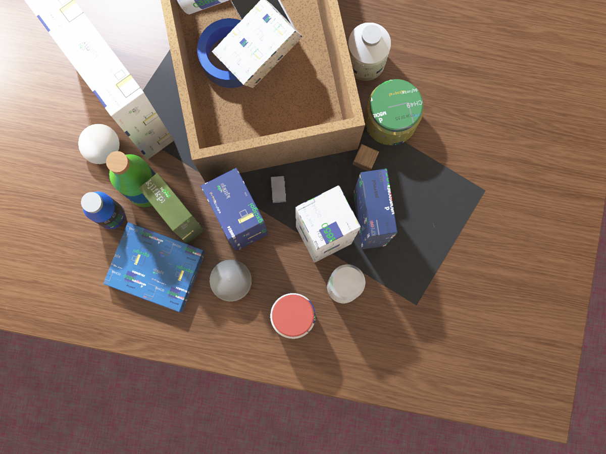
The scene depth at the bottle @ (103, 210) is 1.3 m.
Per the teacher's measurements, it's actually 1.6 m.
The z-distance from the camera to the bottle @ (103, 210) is 1.6 m.
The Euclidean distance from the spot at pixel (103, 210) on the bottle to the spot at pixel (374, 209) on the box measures 0.5 m.
